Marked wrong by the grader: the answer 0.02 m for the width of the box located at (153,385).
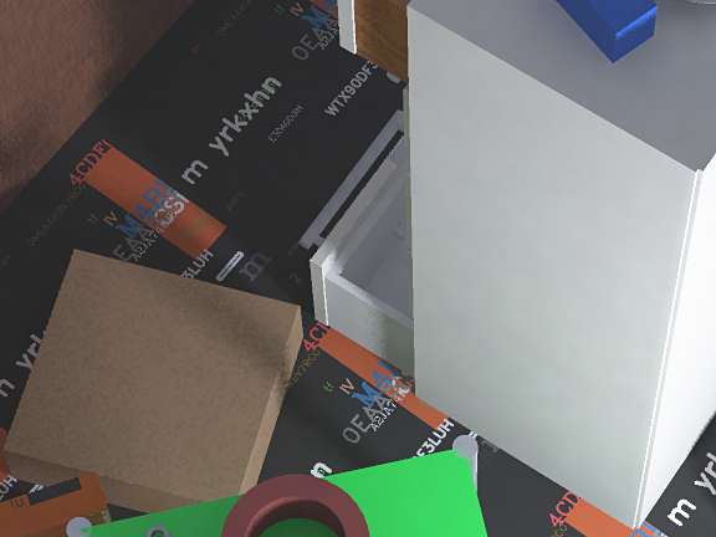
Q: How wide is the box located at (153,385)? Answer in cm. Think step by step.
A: Depth ≈ 248.7 cm
Edges: (35, 360), (275, 423)
Apparent span = √((275 - 35)² + (423 - 360)²) = 248 px
Focal length ≈ 2960 px
True span = depth · apparent span / focal length = 248.7 · 248 / 2960 = 20.8 cm
